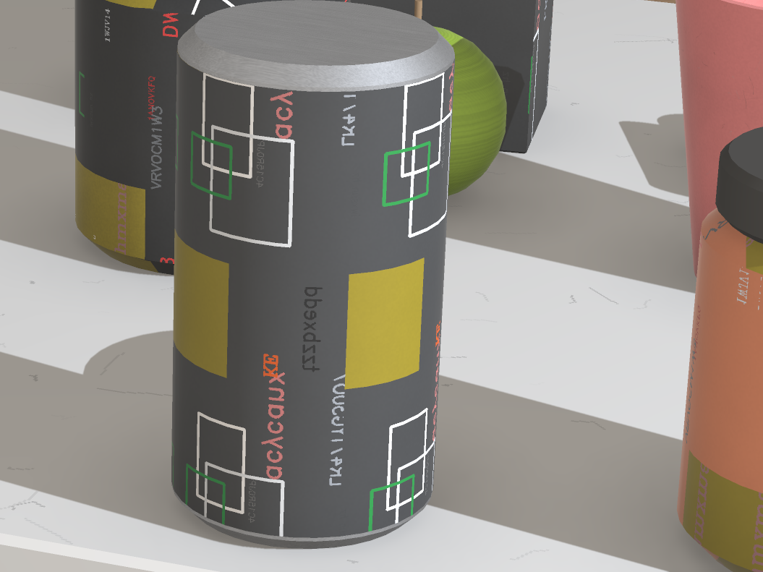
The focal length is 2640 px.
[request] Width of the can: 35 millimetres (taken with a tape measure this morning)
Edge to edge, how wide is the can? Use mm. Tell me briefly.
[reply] 35 millimetres wide.
